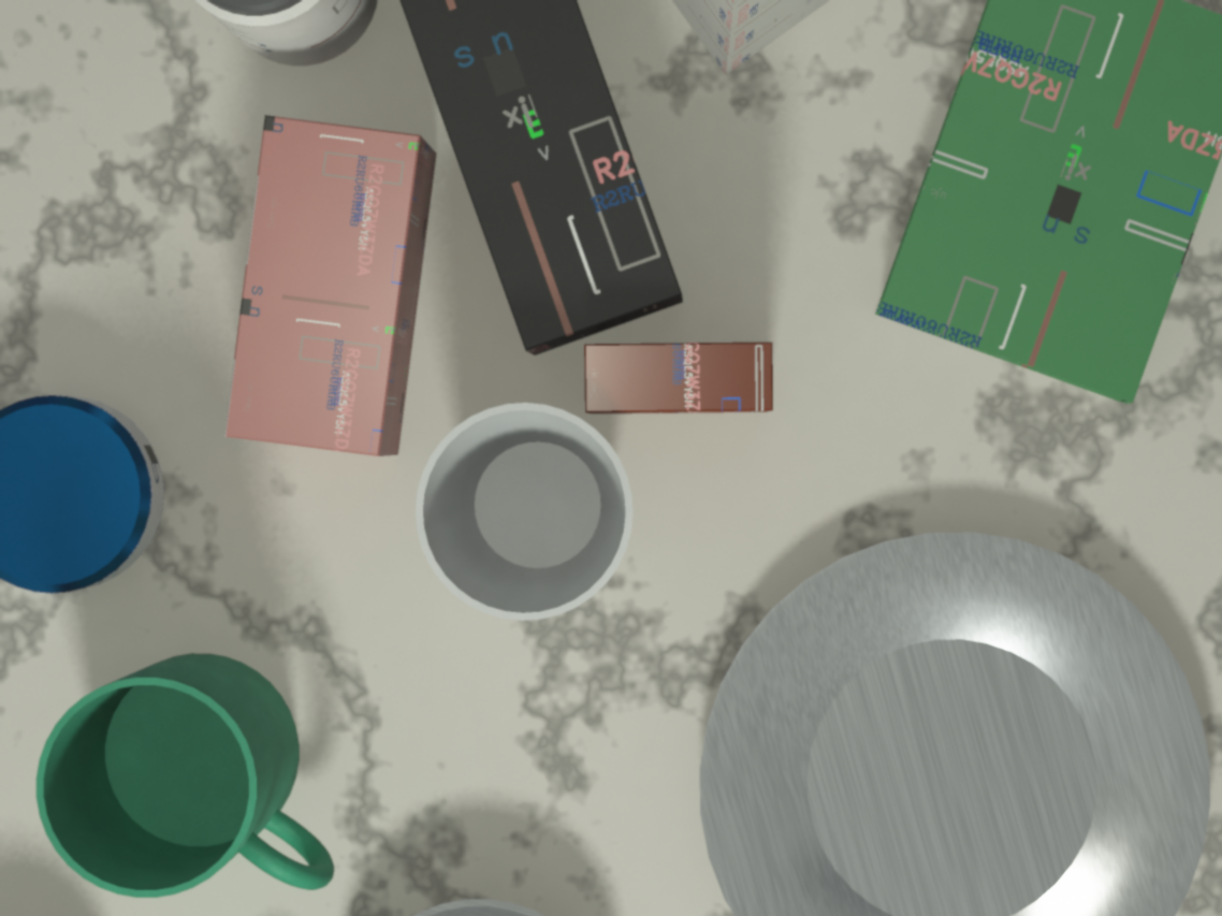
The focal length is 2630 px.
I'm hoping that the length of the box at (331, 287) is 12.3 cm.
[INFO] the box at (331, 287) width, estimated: 7.7 cm
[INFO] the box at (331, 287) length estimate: 13.3 cm
